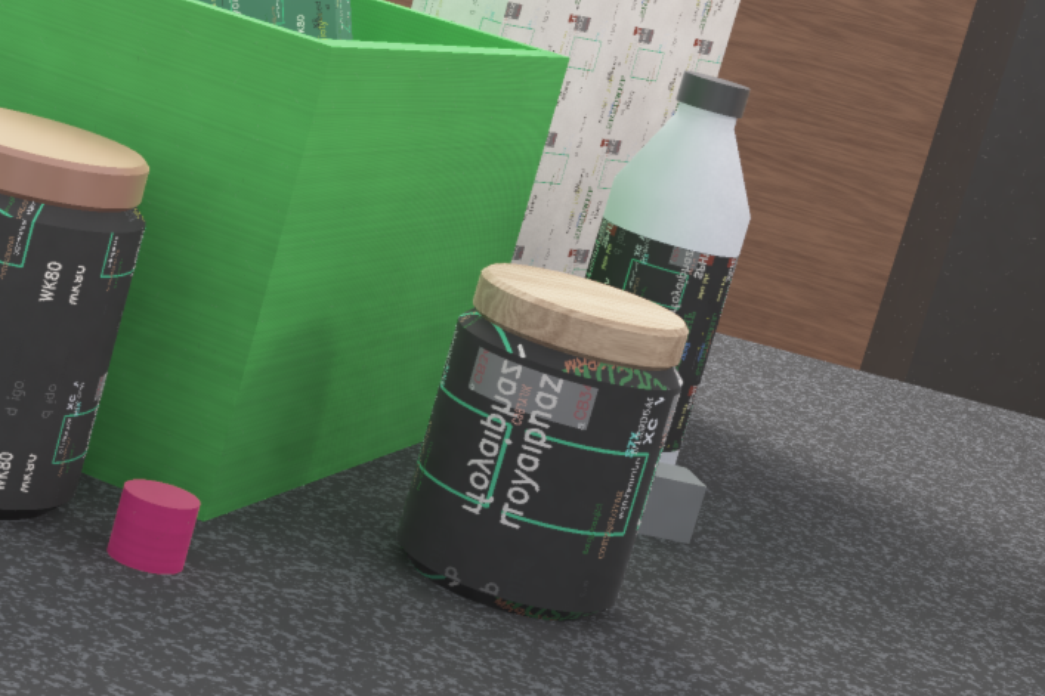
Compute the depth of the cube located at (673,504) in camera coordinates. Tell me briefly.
0.972 m from the camera.
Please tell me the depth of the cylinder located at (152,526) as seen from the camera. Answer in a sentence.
It's about 0.762 m away.
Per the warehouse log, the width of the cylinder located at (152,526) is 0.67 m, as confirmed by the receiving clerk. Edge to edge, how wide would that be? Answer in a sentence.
About 0.025 m, going by the photo. Is 0.67 m a typo?
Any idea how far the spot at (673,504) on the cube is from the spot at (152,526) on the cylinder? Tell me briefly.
0.287 m
